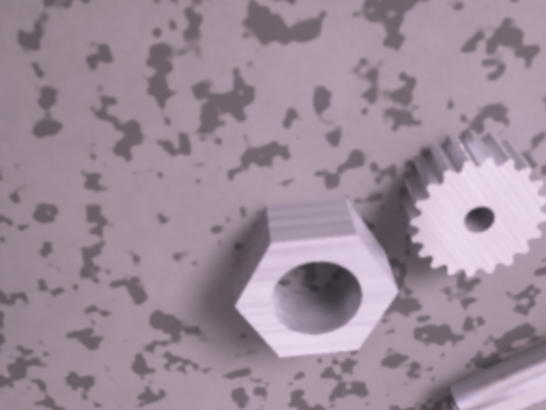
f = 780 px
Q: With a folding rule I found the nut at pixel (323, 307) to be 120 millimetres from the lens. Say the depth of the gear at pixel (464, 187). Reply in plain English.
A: The camera is separated from the gear at pixel (464, 187) by 107 millimetres.
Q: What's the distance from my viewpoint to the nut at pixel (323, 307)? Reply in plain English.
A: In camera coordinates, the nut at pixel (323, 307) has a depth of 120 millimetres.
